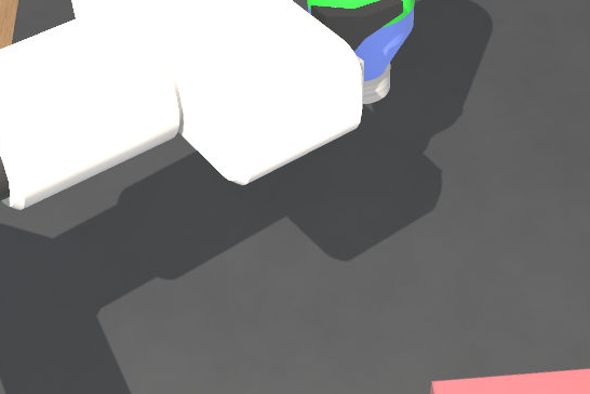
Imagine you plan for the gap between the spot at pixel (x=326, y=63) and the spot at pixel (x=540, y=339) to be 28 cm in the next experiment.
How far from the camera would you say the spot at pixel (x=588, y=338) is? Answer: approx. 64 cm
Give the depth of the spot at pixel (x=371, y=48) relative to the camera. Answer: approx. 54 cm
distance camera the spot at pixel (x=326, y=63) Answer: approx. 46 cm
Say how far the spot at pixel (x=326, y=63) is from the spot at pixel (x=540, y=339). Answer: approx. 25 cm
